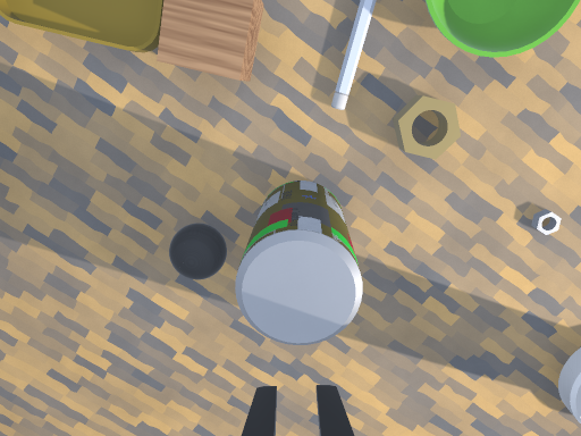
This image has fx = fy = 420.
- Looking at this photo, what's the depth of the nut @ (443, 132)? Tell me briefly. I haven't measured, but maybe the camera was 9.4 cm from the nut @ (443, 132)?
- About 29.2 cm.
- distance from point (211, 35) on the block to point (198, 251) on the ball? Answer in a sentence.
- They're about 14.1 cm apart.
